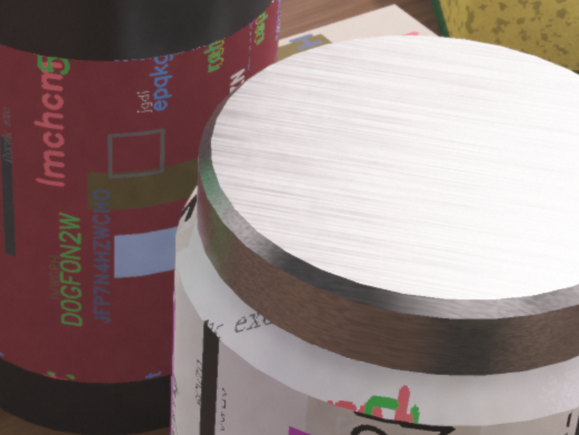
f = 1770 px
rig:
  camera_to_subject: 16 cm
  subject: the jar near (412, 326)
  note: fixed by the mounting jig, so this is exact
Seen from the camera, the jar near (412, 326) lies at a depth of 16 cm.
